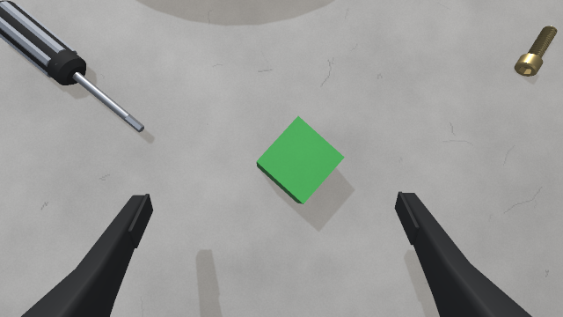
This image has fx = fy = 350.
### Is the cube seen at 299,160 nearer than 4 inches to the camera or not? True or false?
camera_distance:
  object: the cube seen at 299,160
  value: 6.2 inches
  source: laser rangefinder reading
false

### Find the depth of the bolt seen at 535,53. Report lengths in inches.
7.5 inches

